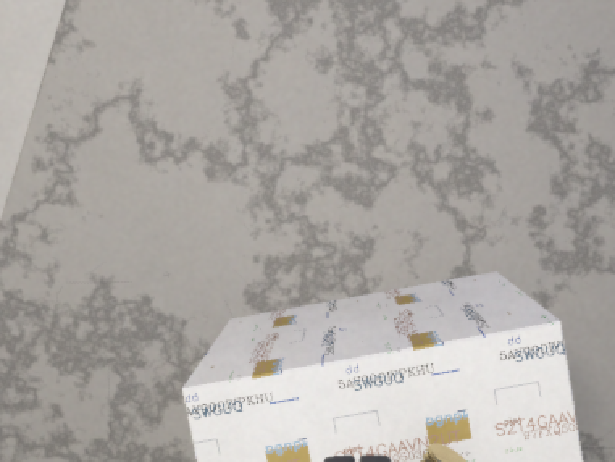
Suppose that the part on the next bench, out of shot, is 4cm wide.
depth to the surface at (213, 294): 28cm
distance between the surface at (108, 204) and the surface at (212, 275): 6cm
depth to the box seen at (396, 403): 19cm
